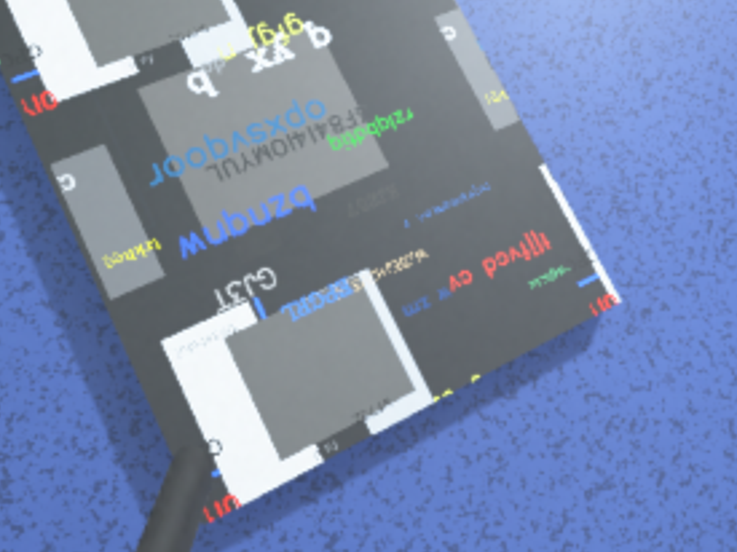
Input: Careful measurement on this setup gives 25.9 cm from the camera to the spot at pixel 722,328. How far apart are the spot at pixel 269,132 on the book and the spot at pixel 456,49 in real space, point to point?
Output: 6.2 cm
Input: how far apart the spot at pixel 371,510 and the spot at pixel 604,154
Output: 12.8 cm
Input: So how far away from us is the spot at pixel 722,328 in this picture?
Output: 25.9 cm
